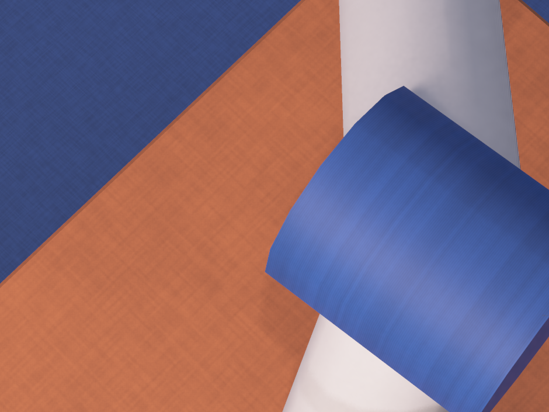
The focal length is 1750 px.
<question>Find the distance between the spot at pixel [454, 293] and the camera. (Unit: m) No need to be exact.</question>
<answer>0.36</answer>
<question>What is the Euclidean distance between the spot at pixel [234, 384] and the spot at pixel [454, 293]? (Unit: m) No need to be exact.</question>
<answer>0.33</answer>
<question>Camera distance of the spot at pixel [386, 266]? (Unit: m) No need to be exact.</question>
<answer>0.36</answer>
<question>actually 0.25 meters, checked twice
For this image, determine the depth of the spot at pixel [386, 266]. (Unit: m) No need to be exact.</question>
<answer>0.25</answer>
